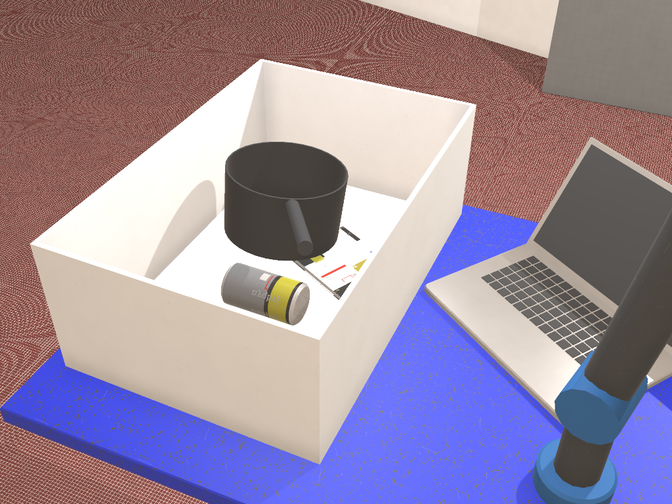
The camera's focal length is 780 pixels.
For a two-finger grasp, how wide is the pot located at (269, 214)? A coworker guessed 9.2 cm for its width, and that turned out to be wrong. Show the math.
Distance ≈ 125.2 cm
Endpoints: (224, 199), (343, 203)
Size in pixels = sqrt((343 - 224)^2 + (203 - 199)^2) = 119 px
Actual size = distance * size in pixels / focal length = 125.2 * 119 / 780 = 19.1 cm
